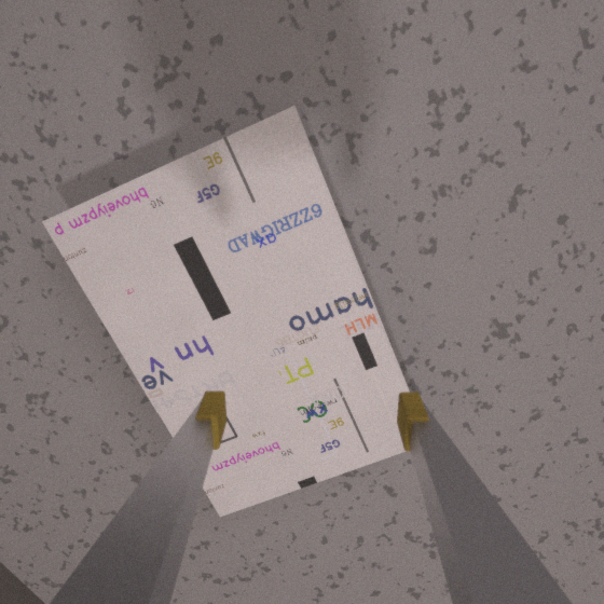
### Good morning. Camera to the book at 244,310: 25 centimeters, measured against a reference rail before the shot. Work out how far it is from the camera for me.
25 centimeters

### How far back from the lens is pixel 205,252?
24 centimeters

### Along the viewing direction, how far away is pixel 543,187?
25.8 centimeters

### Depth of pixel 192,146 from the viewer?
25.1 centimeters

